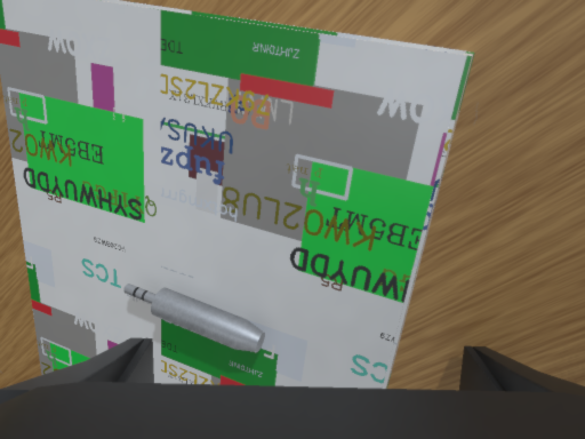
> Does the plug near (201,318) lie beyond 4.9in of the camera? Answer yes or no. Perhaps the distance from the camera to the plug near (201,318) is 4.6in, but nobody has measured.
yes
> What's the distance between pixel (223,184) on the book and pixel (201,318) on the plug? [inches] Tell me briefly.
Around 1.7in.
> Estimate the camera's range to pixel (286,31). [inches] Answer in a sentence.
The camera is 4.7in from pixel (286,31).
